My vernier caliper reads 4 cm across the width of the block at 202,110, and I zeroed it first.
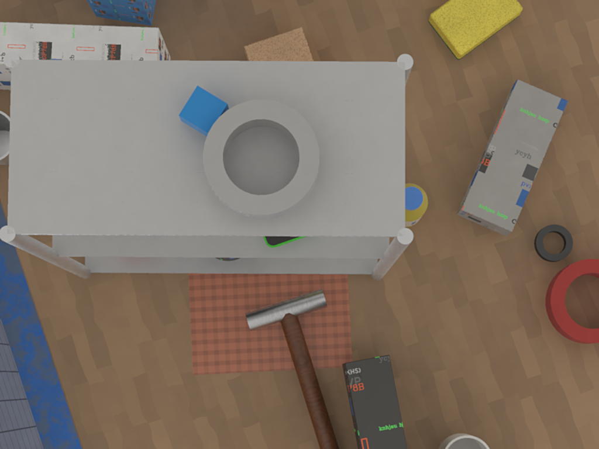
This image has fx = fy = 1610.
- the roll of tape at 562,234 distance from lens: 251 cm.
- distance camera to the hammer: 248 cm.
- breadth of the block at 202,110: 4 cm.
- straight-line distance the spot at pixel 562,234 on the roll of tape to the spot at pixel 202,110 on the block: 87 cm.
